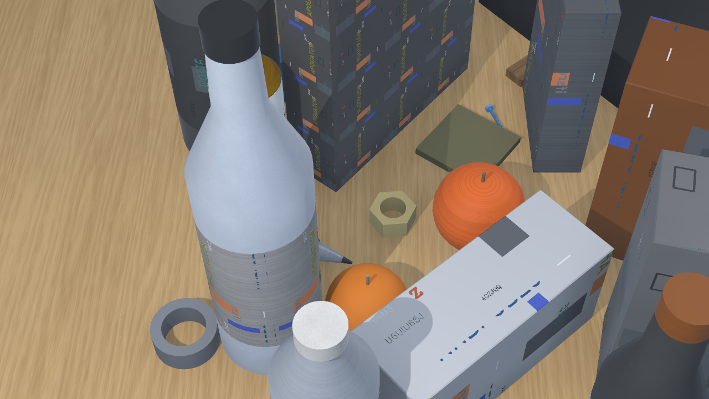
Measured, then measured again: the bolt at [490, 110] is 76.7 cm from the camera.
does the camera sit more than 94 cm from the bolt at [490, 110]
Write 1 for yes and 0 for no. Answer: 0
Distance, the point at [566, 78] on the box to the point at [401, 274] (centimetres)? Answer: approx. 16.8 cm
